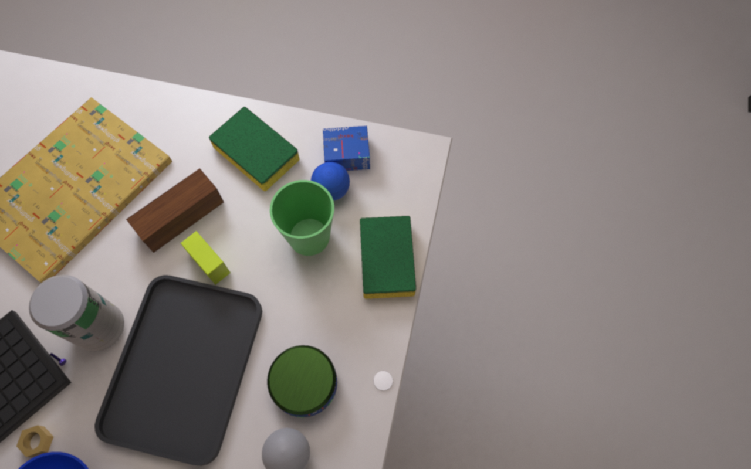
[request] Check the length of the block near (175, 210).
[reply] 11.9 cm
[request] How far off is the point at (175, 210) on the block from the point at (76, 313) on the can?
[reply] 19.3 cm
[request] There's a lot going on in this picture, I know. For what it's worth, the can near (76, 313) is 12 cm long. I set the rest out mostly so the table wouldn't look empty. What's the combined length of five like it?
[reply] 60 cm
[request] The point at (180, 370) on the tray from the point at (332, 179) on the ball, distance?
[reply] 30.5 cm
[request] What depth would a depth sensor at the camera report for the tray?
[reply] 76.7 cm
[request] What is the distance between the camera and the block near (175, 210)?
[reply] 80.5 cm
